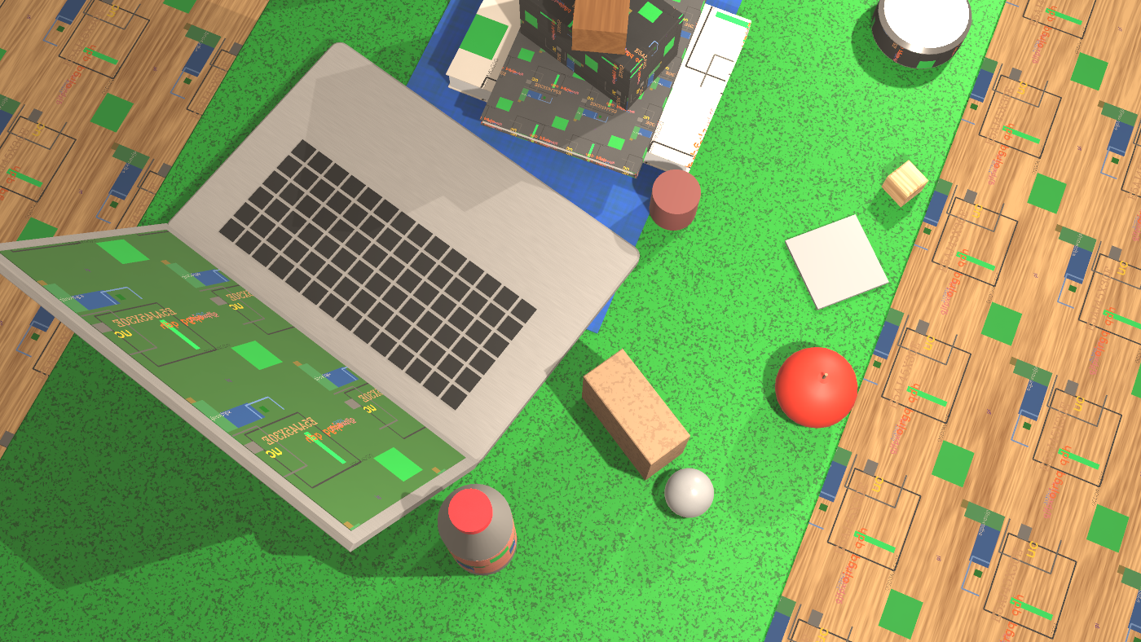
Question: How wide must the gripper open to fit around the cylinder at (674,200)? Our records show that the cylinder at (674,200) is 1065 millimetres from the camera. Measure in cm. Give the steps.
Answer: Depth ≈ 106.5 cm, as given
Opposite edges: (651, 194), (697, 205)
Size in the image = √((697 - 651)² + (205 - 194)²) = 47 px
Focal length ≈ 1240 px
True size = depth · size in the image / focal length = 106.5 · 47 / 1240 = 4.0 cm
